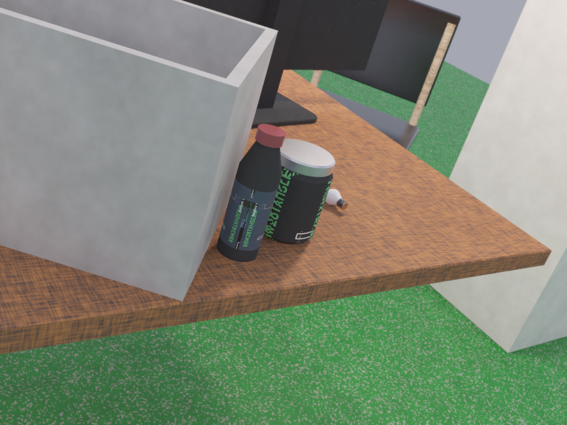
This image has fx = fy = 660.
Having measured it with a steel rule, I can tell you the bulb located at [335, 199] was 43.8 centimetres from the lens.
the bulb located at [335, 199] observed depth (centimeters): 43.8
